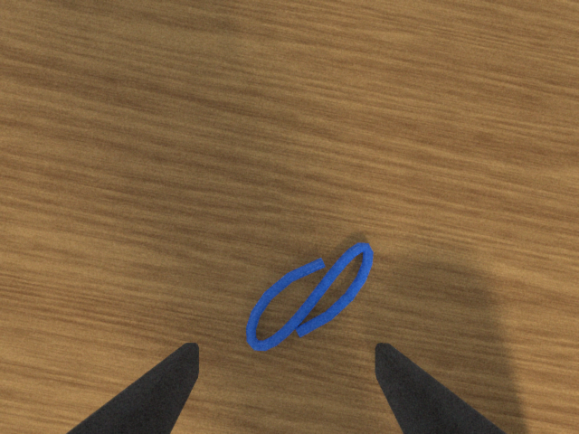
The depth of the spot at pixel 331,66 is 253 millimetres.
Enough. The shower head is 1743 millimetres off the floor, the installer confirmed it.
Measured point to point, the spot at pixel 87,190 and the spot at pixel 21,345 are 110 millimetres apart.
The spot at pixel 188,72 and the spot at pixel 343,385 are 233 millimetres apart.
